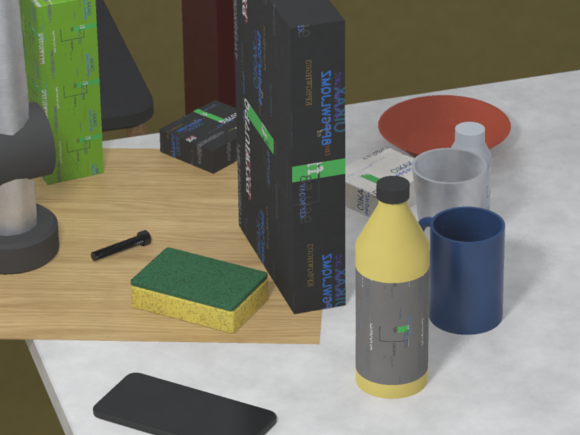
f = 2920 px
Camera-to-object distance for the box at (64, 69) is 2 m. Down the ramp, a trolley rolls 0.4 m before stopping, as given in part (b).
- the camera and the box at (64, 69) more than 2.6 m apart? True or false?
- false
